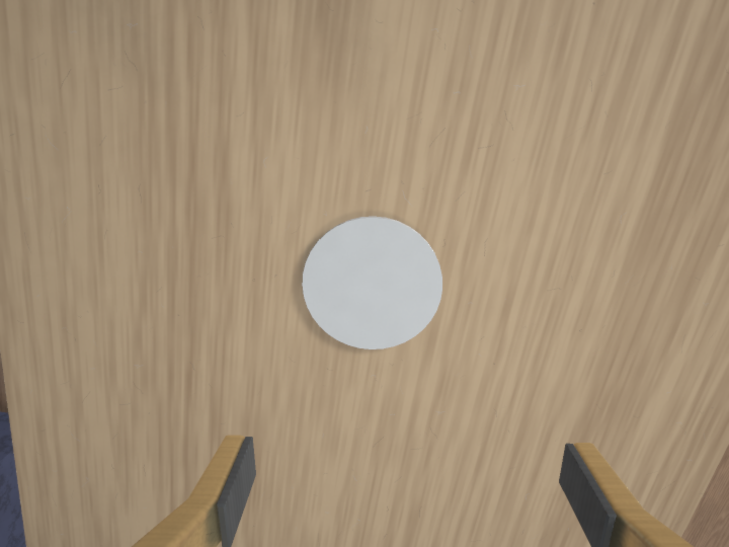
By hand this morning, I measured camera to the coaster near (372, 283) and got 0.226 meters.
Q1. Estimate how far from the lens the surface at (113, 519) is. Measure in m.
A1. The camera is 0.29 meters from the surface at (113, 519).

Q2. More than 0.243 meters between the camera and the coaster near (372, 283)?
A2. no

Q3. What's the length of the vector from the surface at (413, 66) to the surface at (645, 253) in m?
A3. Straight line: 0.144 meters.

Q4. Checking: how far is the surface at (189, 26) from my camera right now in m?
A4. The depth is 0.195 meters.

